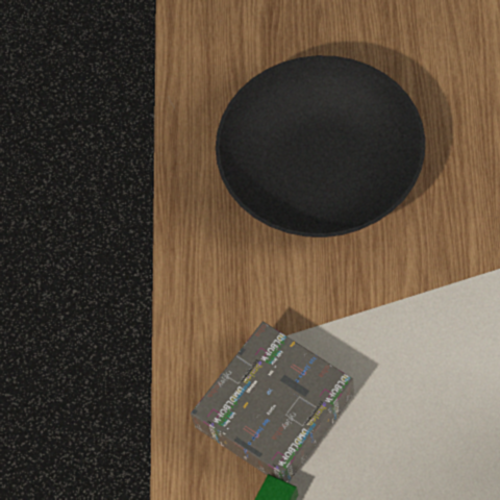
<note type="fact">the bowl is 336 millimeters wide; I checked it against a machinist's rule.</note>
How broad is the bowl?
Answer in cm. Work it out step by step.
Actual size = 33.6 cm, as given
There's nothing to calculate: the width is 33.6 cm.
